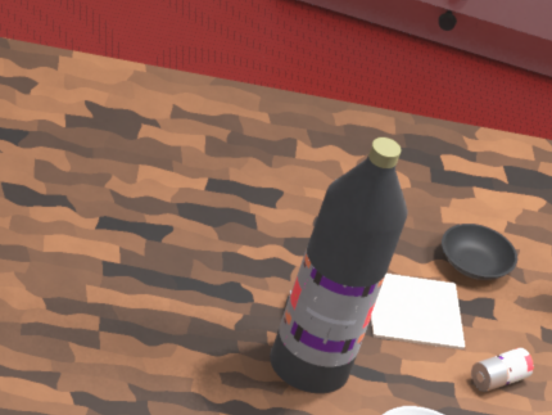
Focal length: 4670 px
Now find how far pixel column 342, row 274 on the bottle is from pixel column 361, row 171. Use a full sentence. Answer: The Euclidean distance from pixel column 342, row 274 on the bottle to pixel column 361, row 171 measures 0.12 metres.
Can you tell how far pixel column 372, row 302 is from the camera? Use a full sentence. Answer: The distance from the camera to pixel column 372, row 302 is 4.9 metres.
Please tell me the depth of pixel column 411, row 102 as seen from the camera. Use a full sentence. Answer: Pixel column 411, row 102 sits 6.82 metres from the camera.
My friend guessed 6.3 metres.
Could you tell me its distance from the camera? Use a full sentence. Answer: Measured from the camera, pixel column 411, row 102 is 6.82 metres away.
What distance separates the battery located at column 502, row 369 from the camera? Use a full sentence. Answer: The battery located at column 502, row 369 sits 5.02 metres from the camera.
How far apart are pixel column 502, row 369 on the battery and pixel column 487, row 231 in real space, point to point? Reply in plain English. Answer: Straight-line distance, pixel column 502, row 369 on the battery to pixel column 487, row 231: 0.24 metres.
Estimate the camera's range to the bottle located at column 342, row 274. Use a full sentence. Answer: Measured from the camera, the bottle located at column 342, row 274 is 4.86 metres away.
